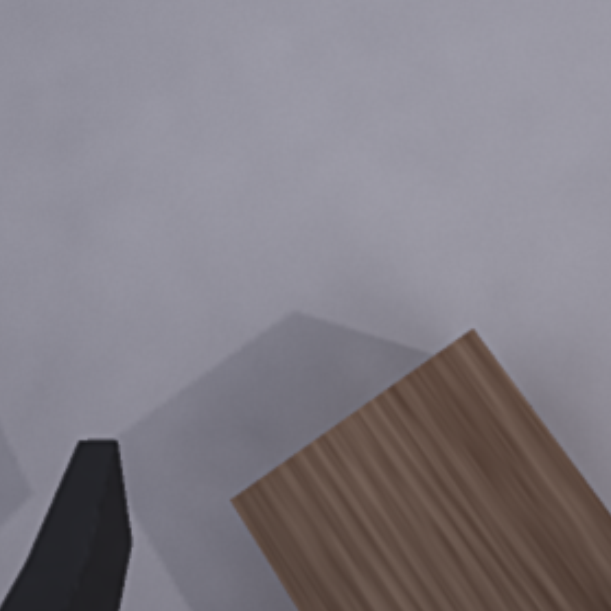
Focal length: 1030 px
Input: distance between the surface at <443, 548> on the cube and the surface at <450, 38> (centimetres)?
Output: 9.5
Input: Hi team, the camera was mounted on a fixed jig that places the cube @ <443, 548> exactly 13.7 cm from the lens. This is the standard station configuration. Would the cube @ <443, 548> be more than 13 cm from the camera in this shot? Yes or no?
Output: yes
